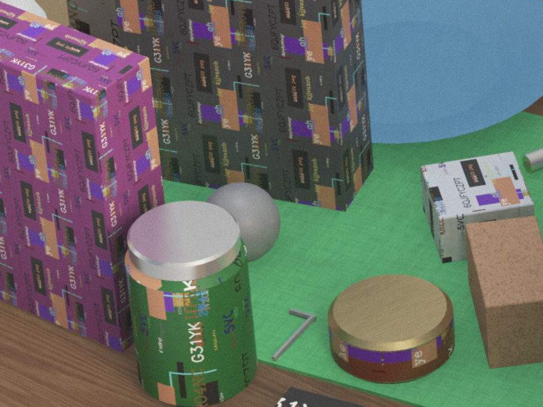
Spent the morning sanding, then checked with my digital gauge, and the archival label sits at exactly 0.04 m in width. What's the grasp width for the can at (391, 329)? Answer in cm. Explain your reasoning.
Depth: about 264.1 cm
Opposite edges: (328, 332), (454, 325)
Size in the image = sqrt((454 - 328)^2 + (332 - 325)^2) = 126 px
Focal length: about 3930 px
True size = depth * size in the image / focal length = 264.1 * 126 / 3930 = 8.5 cm
